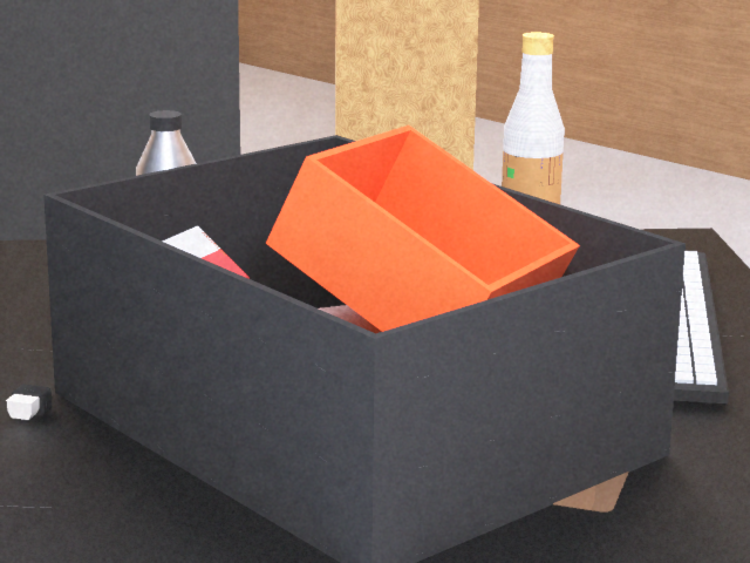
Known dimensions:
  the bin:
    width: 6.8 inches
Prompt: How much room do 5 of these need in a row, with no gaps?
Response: It works out to 34 inches.

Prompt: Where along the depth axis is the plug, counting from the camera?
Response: 54 inches.

